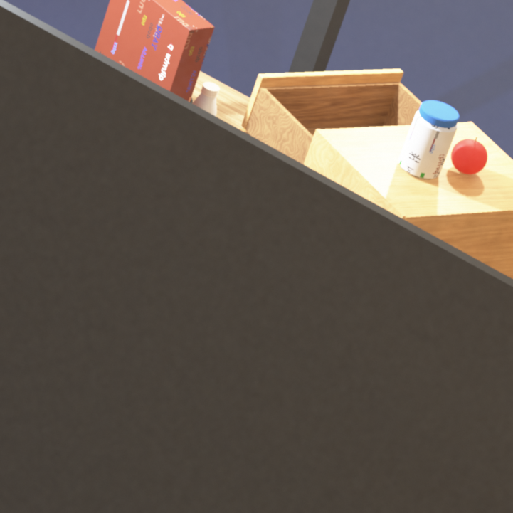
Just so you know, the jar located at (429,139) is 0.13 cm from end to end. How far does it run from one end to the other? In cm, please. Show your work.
0.13 cm can't be right, so I'll go by the picture.
Depth ~ 509.3 cm
Endpoints: (415, 176), (443, 103)
Size in pixels = sqrt((443 - 415)**2 + (176 - 103)**2) = 78 px
Focal length ~ 3120 px
Physical size = depth * size in pixels / focal length = 509.3 * 78 / 3120 = 12.7 cm
